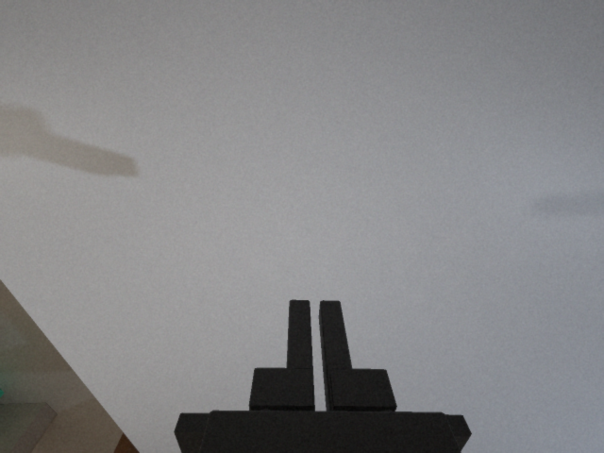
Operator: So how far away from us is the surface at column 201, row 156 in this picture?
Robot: Approximately 18.7 centimeters.
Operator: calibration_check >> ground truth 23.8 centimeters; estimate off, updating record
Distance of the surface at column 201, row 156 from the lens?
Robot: 23.8 centimeters.
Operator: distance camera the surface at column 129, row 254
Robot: Approximately 29.2 centimeters.
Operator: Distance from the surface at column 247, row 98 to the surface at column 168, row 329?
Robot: Approximately 29.7 centimeters.
